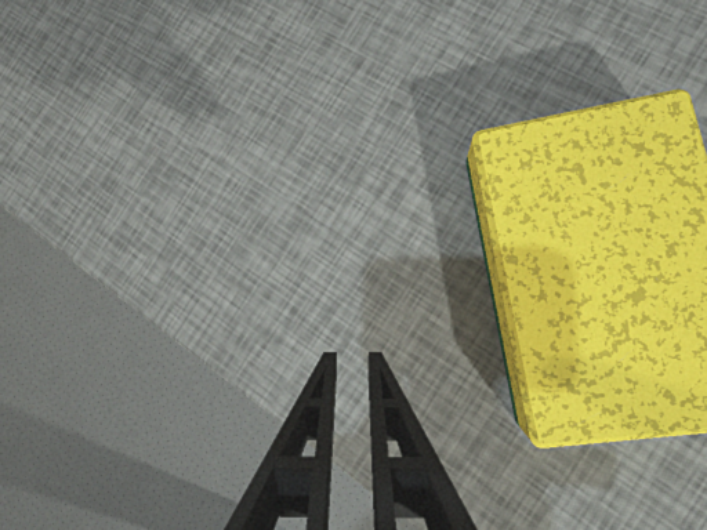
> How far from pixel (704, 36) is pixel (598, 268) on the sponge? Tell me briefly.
As the crow flies, pixel (598, 268) on the sponge to pixel (704, 36) is 110 mm.
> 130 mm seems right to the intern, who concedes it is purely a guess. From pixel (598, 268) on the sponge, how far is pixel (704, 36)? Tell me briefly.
A straight line from pixel (598, 268) on the sponge to pixel (704, 36) would be 110 mm long.
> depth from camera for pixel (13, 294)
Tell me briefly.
The depth of pixel (13, 294) is 916 mm.
